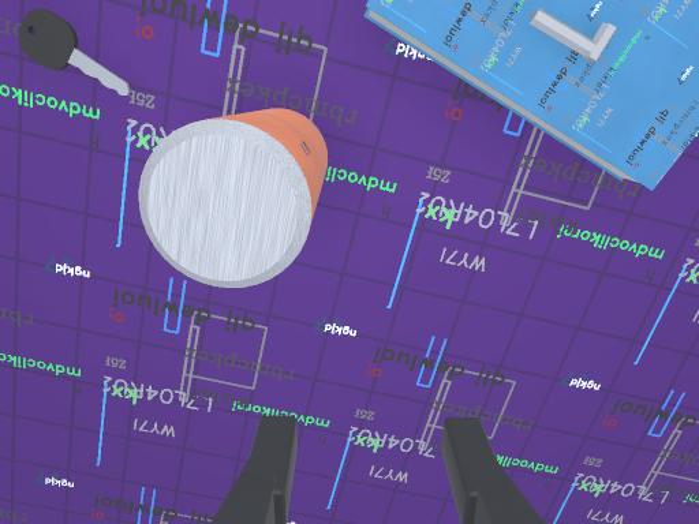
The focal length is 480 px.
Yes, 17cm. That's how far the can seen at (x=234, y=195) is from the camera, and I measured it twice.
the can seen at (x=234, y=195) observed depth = 17cm
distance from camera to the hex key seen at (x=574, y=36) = 26cm
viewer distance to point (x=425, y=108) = 31cm
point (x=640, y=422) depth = 40cm
